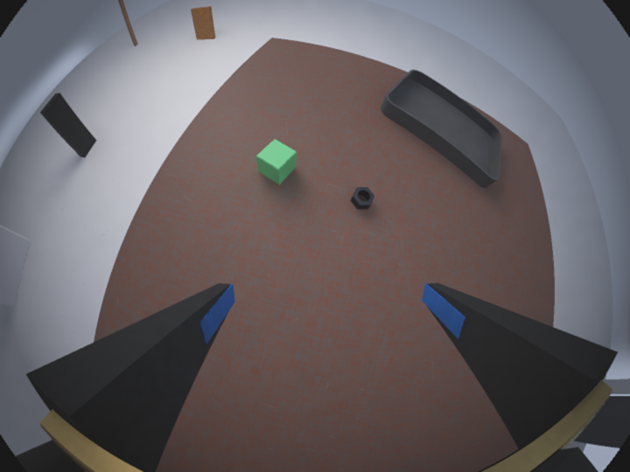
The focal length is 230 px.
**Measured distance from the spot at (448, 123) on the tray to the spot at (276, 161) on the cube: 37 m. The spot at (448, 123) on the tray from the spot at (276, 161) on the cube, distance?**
That 37 m doesn't fit this picture. I'd estimate 36.9 cm.

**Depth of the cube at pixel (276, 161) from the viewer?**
26.1 cm.

